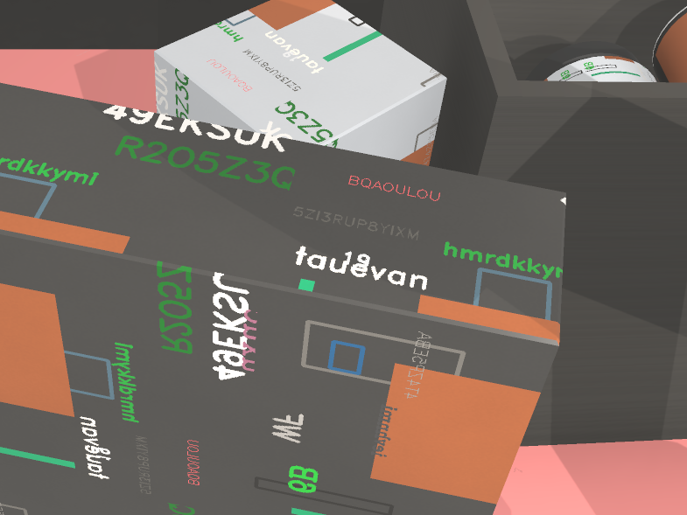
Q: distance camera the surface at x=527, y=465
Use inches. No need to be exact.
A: About 20 in
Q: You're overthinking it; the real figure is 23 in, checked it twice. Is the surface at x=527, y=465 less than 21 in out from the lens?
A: No
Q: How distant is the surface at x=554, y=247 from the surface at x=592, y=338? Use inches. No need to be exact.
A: About 10 in
